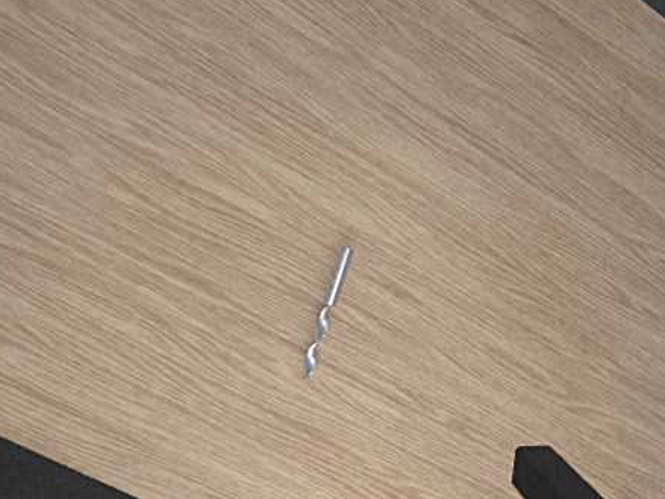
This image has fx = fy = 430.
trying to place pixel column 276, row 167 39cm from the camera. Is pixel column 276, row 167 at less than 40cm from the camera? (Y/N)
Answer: Y
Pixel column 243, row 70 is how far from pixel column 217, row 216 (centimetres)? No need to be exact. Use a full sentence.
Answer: The direct distance between pixel column 217, row 216 and pixel column 243, row 70 works out to 12cm.
